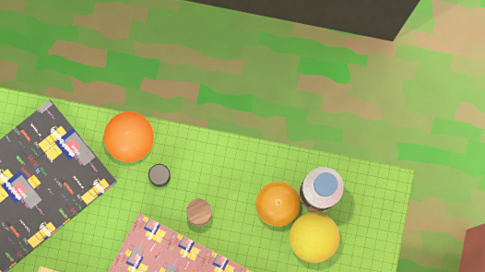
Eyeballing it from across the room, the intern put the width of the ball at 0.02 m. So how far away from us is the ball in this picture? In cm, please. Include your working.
True size ~ 6.4 cm
Edge pixels: (289, 237), (338, 237)
Size in the image = 338 - 289 = 49 px
Focal length ~ 1650 px
Distance = focal length * true size / size in the image = 1650 * 6.4 / 49 = 215.5 cm
